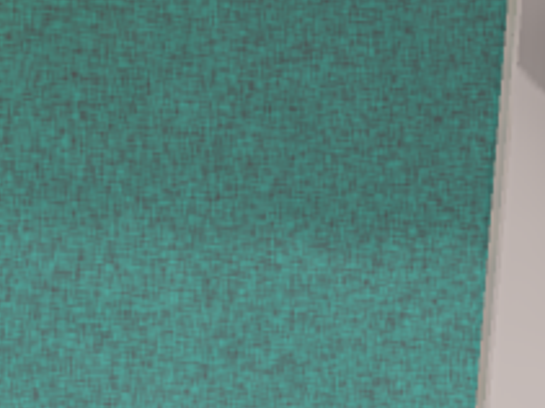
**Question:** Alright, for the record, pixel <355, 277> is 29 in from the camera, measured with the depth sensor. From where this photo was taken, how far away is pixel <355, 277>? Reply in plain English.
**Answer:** The camera sees pixel <355, 277> at a depth of 29 in.

